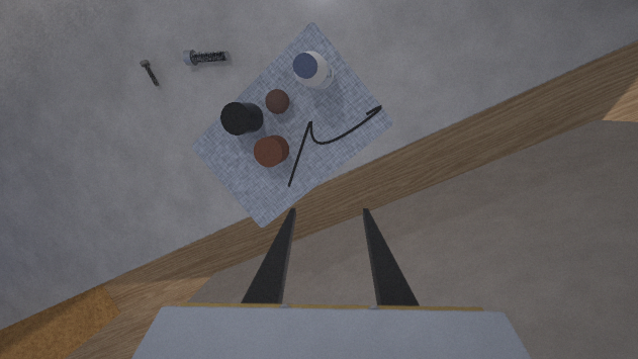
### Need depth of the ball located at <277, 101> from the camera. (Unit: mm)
446 mm

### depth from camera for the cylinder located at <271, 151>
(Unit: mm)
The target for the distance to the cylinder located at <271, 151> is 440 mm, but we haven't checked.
467 mm

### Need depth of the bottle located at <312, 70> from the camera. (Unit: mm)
359 mm

